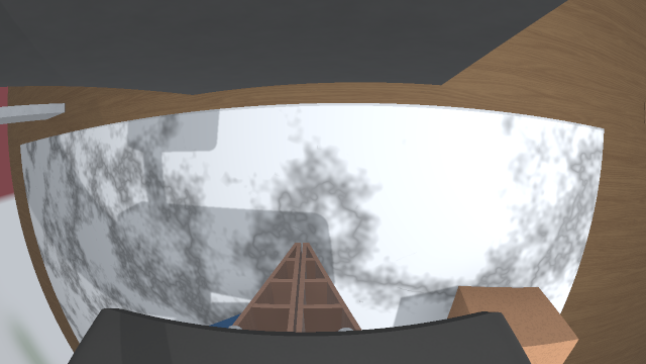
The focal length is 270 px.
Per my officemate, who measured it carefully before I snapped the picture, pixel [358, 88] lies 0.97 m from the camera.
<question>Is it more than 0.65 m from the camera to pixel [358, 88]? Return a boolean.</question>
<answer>True</answer>
